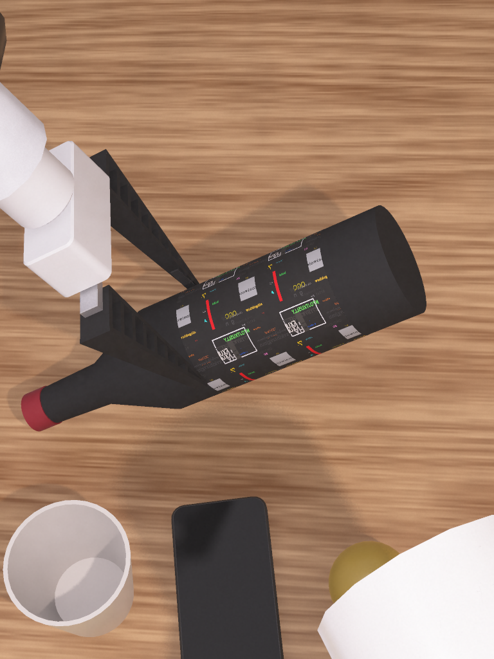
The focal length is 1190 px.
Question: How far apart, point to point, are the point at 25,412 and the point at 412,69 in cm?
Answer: about 45.7cm

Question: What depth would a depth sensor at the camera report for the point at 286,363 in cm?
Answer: about 79.5cm

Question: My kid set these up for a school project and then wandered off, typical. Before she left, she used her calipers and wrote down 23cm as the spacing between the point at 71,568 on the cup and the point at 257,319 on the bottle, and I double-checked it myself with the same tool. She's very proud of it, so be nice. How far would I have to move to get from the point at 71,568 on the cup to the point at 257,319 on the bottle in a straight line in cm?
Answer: 23cm

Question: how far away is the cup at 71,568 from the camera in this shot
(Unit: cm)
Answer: about 82.8cm

